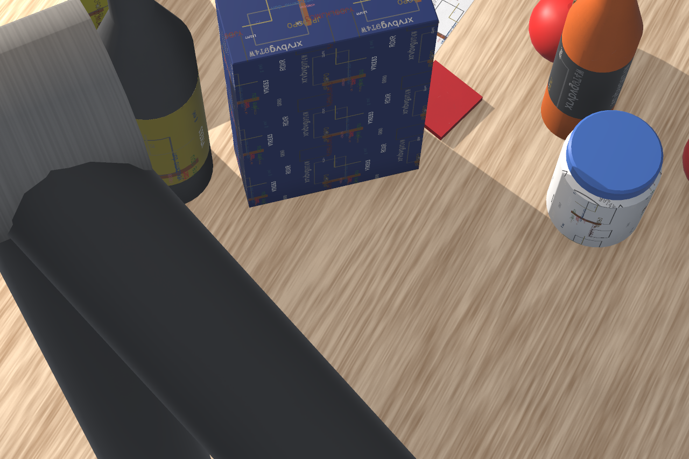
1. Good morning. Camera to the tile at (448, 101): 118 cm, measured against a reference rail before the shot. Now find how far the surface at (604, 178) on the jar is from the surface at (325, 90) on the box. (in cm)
22.8
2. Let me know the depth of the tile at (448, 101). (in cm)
118
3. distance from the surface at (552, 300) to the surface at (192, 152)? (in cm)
31.6
